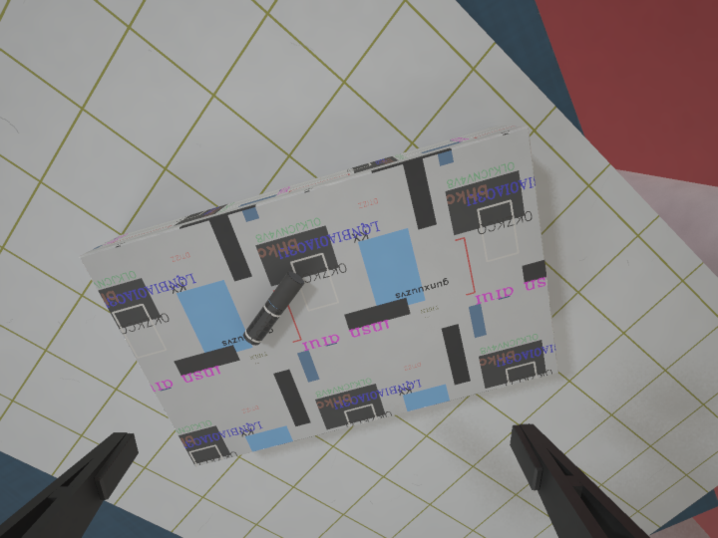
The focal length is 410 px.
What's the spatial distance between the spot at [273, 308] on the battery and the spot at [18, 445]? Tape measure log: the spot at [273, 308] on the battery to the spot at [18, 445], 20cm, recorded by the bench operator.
The distance from the spot at [273, 308] on the battery to the spot at [18, 445] is 20cm.

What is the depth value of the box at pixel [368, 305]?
The scene depth at the box at pixel [368, 305] is 18.3cm.

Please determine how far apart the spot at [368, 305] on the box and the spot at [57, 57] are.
The straight-line distance between the spot at [368, 305] on the box and the spot at [57, 57] is 17.1cm.

